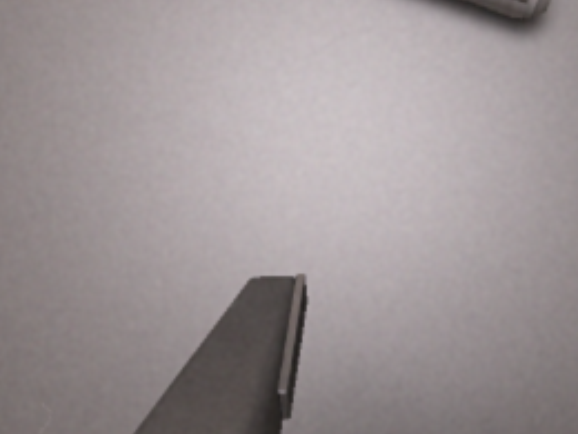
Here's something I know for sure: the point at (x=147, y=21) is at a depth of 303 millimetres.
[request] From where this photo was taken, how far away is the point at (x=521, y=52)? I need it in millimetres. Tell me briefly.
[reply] The point at (x=521, y=52) has a depth from the camera of 292 millimeters.
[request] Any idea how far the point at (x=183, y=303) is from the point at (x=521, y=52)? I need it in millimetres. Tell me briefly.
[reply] The point at (x=183, y=303) and the point at (x=521, y=52) are 127 millimeters apart.
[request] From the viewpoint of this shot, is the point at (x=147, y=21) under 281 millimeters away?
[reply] Nope.
